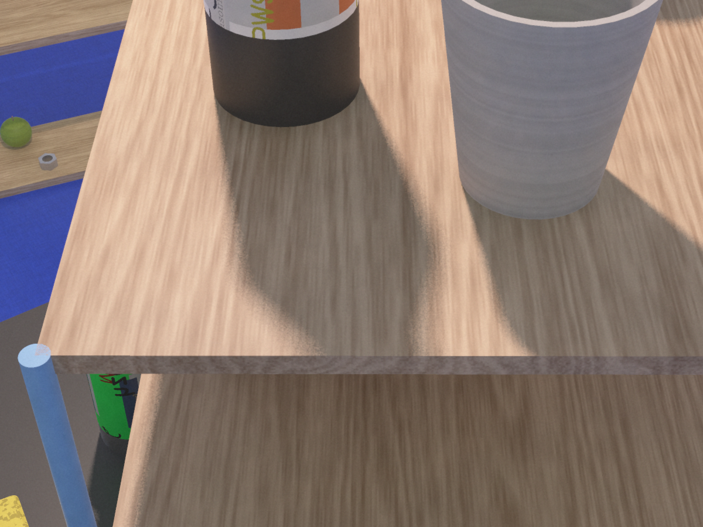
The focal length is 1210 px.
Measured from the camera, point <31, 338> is 79 cm away.
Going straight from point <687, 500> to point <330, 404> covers 16 cm.
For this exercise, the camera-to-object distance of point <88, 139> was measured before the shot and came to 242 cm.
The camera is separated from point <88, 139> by 242 cm.
